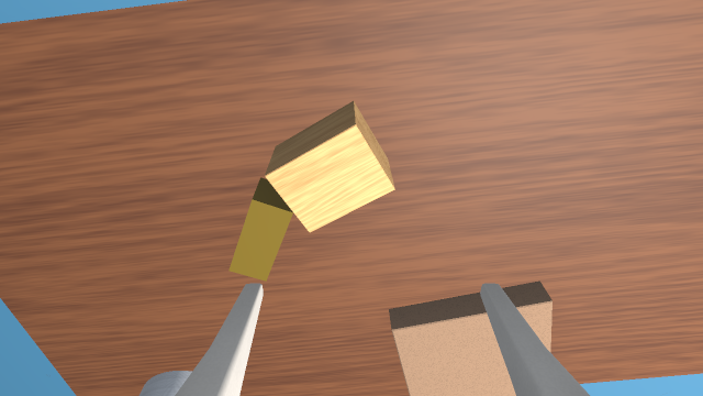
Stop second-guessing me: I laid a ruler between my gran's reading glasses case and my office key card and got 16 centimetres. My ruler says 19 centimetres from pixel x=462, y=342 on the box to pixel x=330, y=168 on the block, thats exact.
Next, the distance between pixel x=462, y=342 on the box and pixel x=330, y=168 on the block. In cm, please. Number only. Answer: 19
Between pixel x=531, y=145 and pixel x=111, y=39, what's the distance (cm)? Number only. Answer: 25
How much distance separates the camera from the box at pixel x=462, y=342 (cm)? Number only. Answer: 30.4
